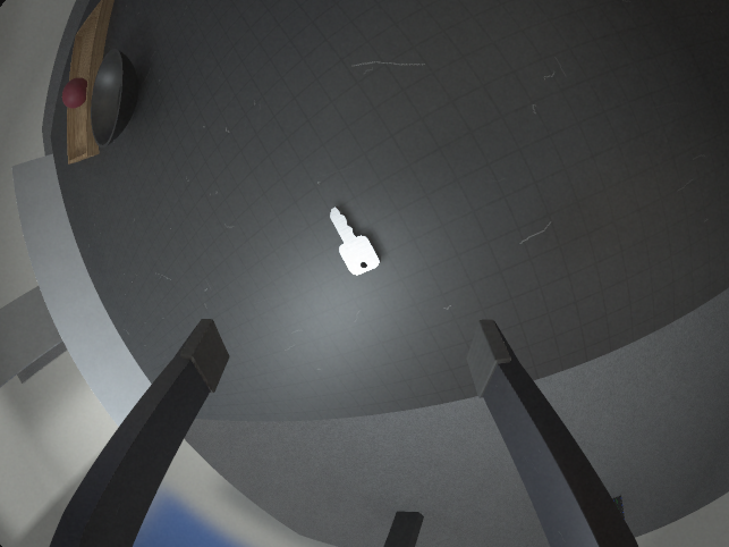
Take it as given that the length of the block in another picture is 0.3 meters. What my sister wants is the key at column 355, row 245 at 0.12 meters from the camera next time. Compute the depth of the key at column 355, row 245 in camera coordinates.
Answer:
0.15 meters
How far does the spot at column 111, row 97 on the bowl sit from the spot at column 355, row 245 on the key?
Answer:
0.31 meters
